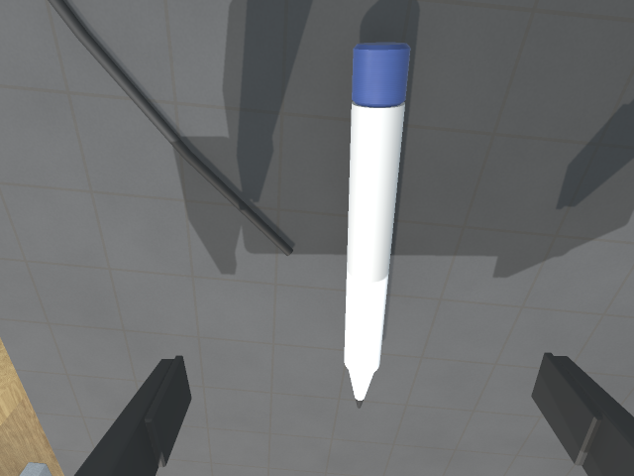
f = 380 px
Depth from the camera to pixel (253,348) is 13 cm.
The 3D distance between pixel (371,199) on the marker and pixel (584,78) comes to 5.4 cm.
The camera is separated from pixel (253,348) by 13 cm.
